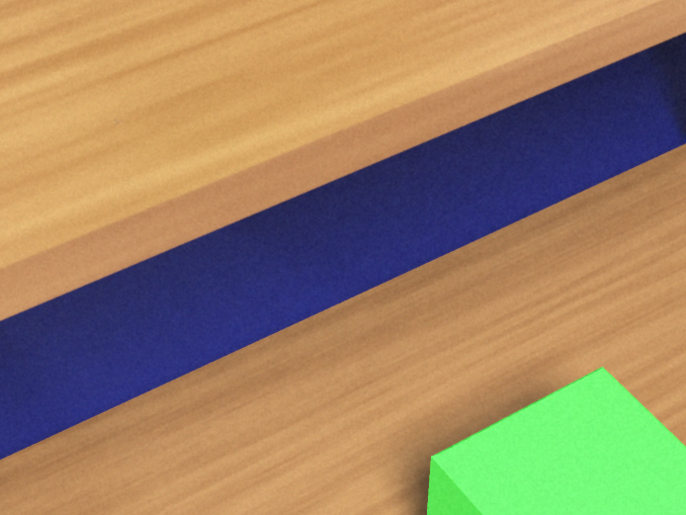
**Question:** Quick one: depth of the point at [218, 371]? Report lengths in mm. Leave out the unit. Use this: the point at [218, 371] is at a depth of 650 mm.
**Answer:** 650

